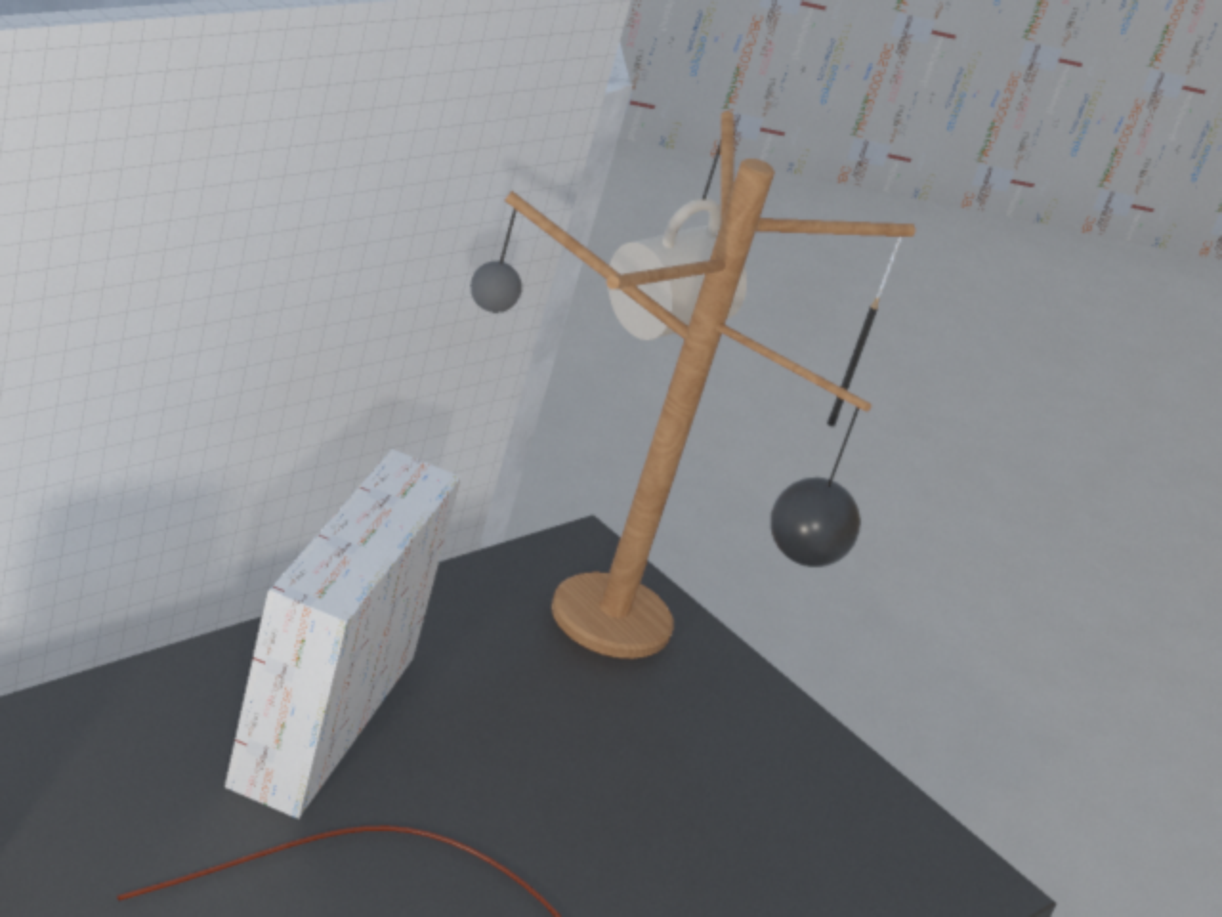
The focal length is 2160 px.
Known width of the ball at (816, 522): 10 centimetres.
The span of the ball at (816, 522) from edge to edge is 10 centimetres.
